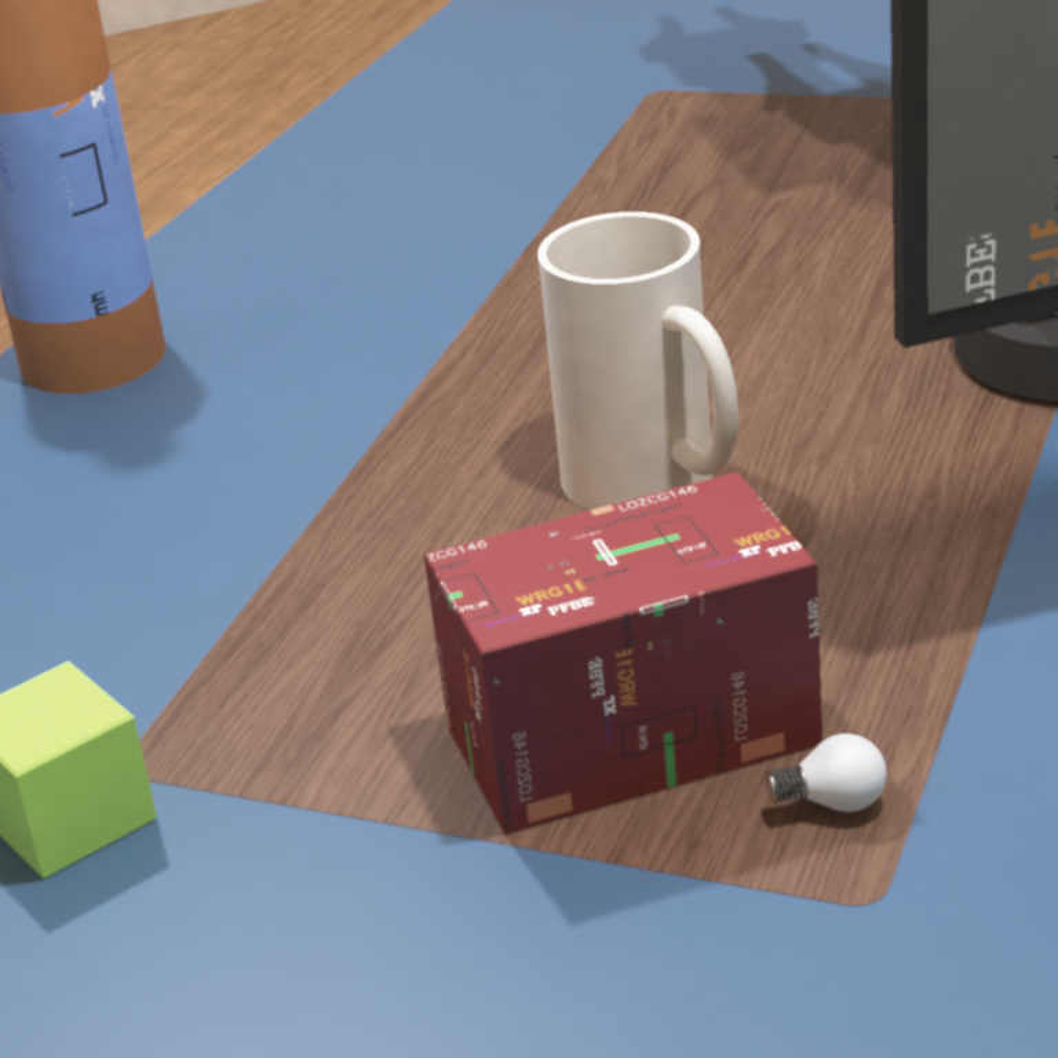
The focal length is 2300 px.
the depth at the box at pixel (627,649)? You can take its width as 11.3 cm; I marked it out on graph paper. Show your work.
Physical size ≈ 11.3 cm (given)
Edge pixels: (443, 699), (818, 601)
Apparent size = √((818 - 443)² + (699 - 601)²) = 388 px
Distance = focal length × physical size / apparent size = 2300 × 11.3 / 388 = 67.0 cm
